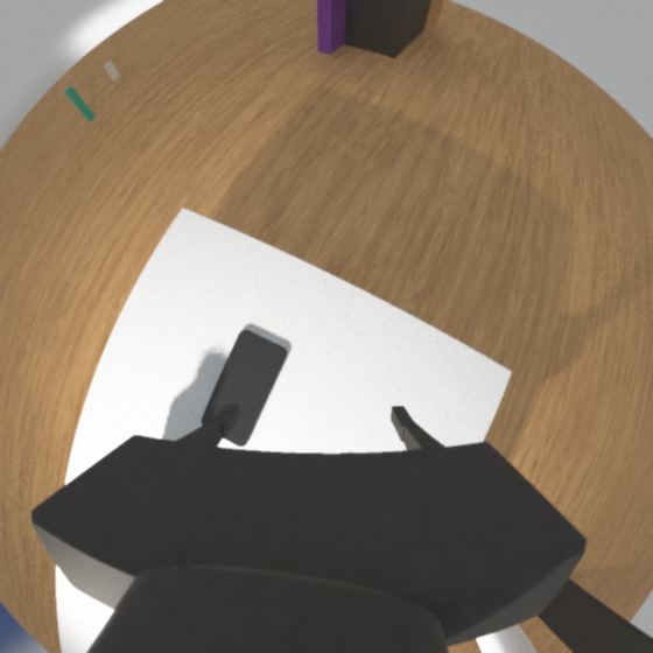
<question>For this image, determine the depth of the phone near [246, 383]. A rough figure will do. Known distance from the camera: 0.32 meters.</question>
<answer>From what you told me, 0.32 meters.</answer>
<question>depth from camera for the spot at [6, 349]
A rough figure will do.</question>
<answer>It's 0.89 meters away.</answer>
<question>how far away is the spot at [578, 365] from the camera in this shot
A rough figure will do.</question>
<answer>That's 0.89 meters.</answer>
